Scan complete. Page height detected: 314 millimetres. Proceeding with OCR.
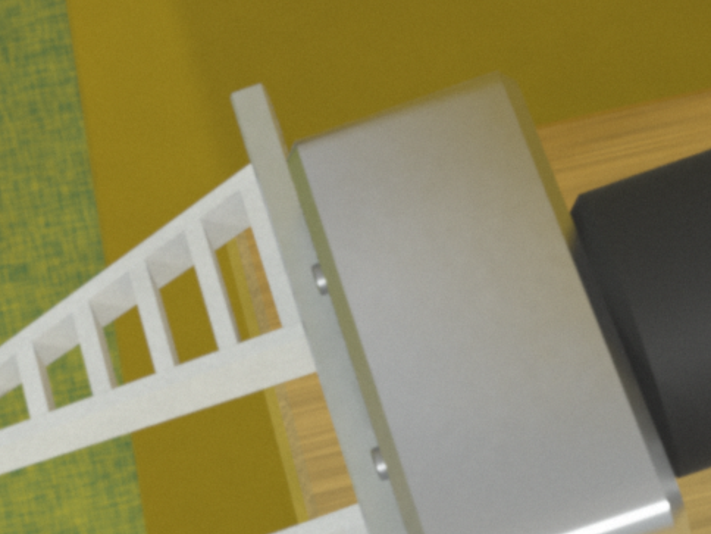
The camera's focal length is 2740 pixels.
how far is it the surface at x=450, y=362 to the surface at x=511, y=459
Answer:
about 19 millimetres
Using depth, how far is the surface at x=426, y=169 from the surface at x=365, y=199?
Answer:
about 10 millimetres
